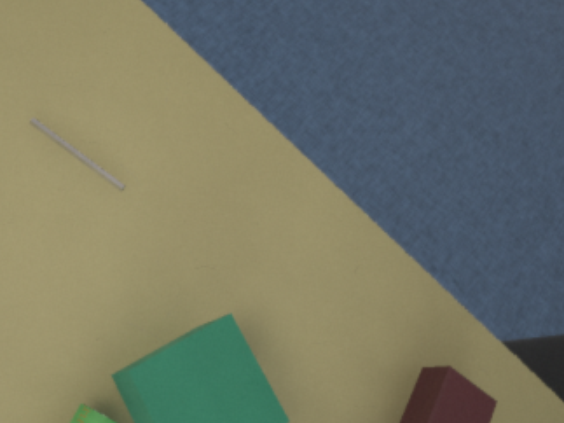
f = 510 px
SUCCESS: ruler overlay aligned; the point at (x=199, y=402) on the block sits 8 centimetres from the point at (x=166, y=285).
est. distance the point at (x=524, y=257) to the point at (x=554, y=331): 22.7 centimetres
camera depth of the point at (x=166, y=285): 27.3 centimetres
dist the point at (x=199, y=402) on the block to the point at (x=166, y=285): 8 centimetres
